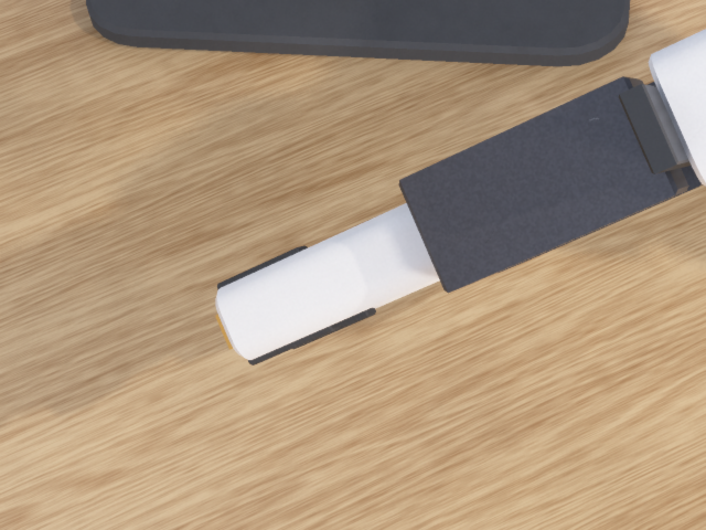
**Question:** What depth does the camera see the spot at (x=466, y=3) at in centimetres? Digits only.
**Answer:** 62.2

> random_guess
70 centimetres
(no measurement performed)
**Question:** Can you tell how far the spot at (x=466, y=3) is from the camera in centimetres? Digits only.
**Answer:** 62.2

